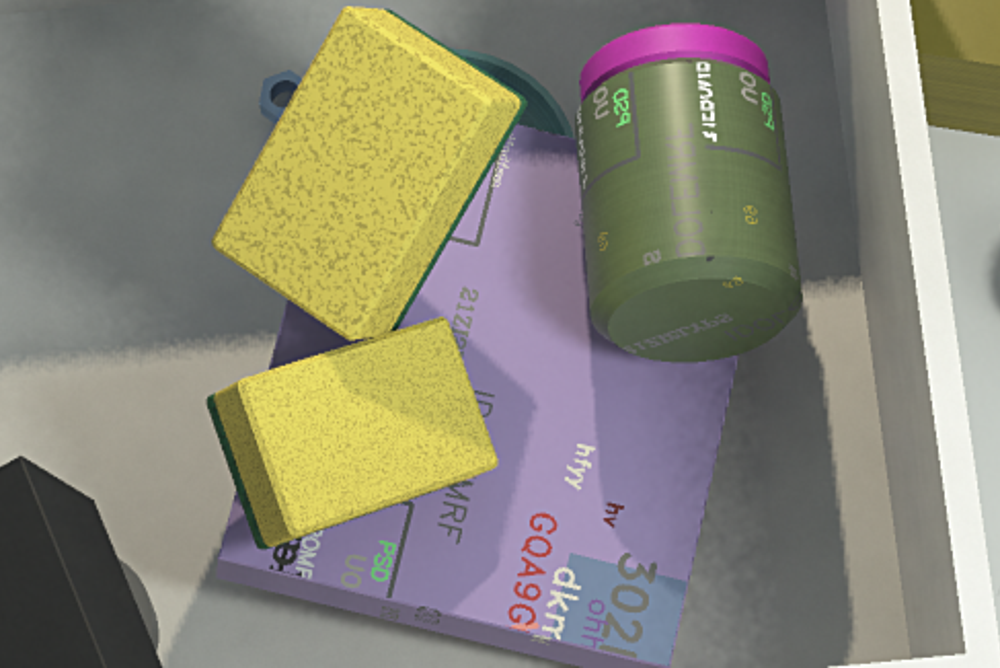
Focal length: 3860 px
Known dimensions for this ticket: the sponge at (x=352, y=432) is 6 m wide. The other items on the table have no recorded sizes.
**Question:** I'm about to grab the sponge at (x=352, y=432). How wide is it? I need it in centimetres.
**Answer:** It looks closer to 6 centimetres, so I'd double-check that 6 m.

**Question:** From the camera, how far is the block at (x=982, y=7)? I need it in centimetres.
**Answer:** ~150 centimetres

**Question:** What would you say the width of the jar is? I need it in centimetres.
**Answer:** ~8 centimetres

